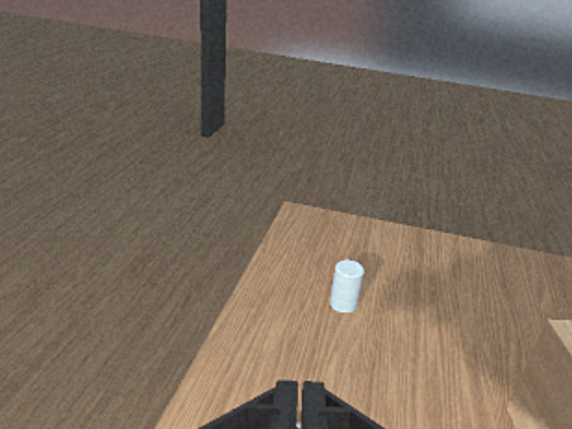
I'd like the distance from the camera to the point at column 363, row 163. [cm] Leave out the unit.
259
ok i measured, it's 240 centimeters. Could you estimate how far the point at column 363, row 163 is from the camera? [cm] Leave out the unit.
240
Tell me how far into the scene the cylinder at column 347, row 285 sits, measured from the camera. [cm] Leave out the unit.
34.4
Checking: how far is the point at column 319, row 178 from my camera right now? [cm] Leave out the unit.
221.9
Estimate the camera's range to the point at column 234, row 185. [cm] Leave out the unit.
209.3
